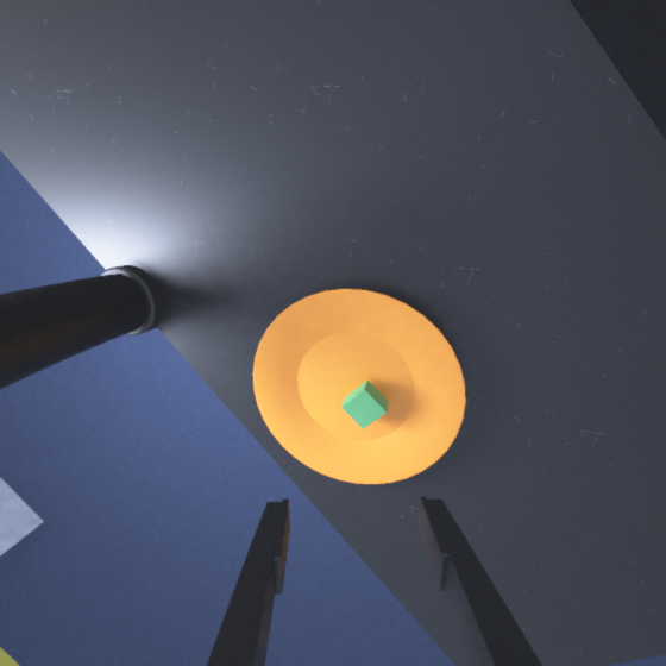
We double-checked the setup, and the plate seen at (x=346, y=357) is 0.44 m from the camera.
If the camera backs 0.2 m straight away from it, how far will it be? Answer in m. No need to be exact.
0.64 m

